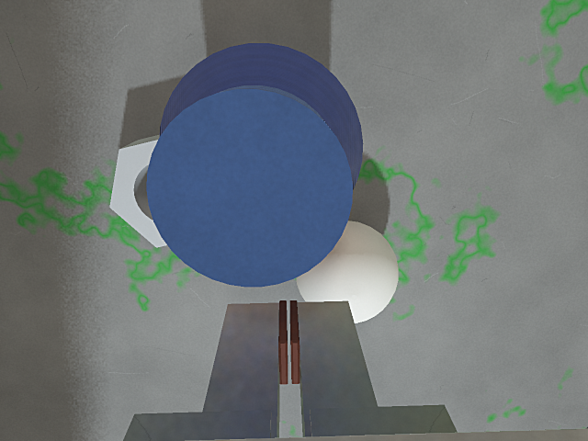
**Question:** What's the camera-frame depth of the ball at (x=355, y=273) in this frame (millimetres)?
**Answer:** 146

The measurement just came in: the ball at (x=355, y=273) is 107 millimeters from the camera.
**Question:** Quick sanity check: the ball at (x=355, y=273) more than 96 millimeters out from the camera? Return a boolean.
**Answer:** true

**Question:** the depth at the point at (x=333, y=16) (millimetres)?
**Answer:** 112

